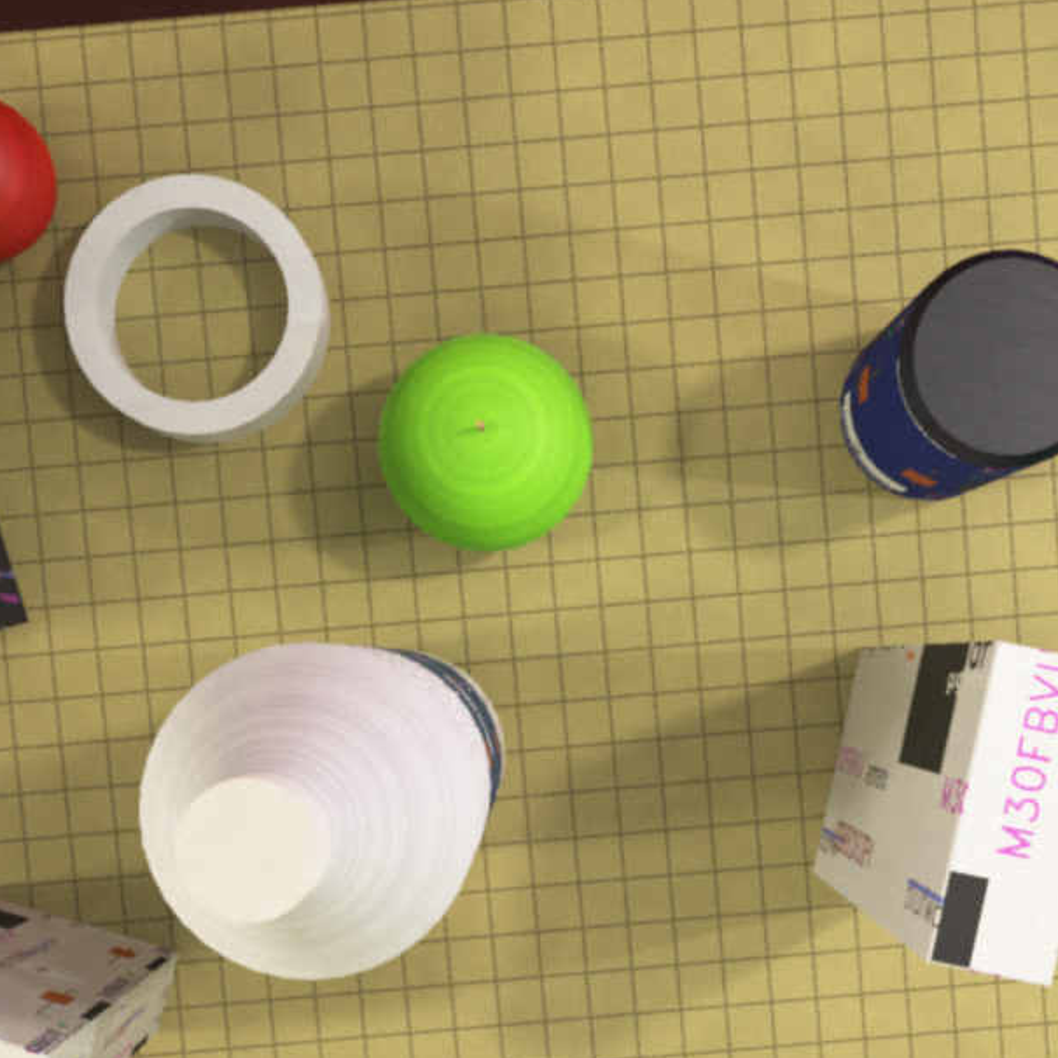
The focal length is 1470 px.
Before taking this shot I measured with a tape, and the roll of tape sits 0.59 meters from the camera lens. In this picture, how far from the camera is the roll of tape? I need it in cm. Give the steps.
Depth = 59.0 cm (your figure)
No estimate is needed, so the answer is 59.0 cm.
